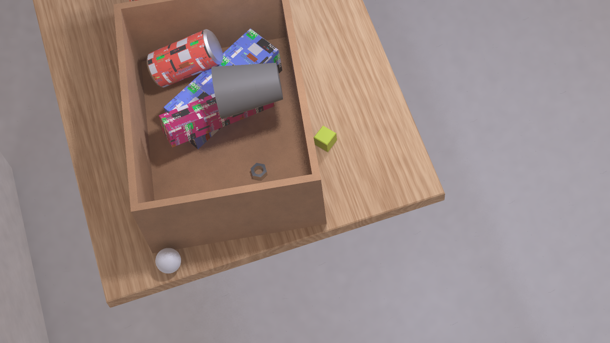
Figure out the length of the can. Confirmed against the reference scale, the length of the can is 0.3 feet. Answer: 0.3 feet
